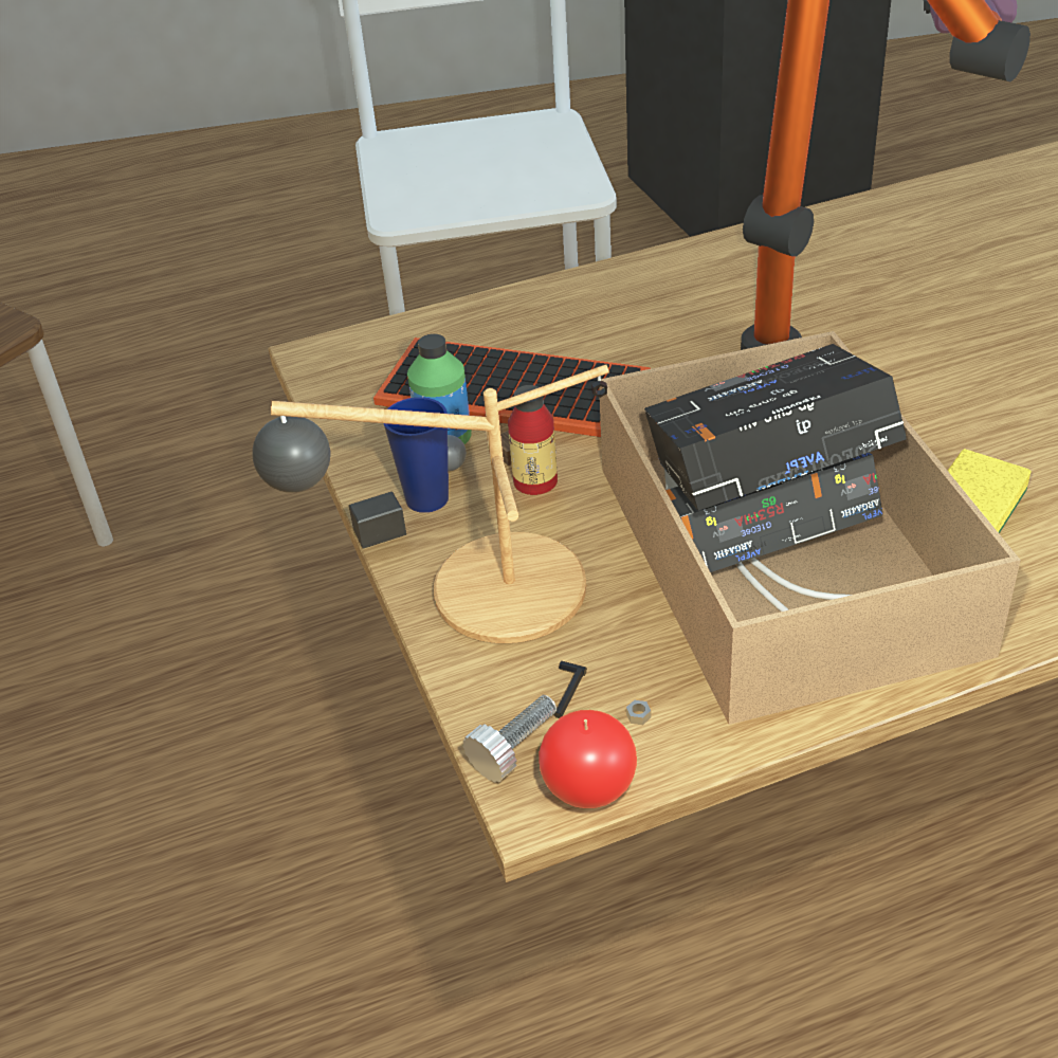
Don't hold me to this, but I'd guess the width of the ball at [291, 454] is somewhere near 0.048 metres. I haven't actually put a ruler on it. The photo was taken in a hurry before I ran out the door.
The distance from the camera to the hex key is 1.232 metres.
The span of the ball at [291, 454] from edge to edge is 0.066 metres.
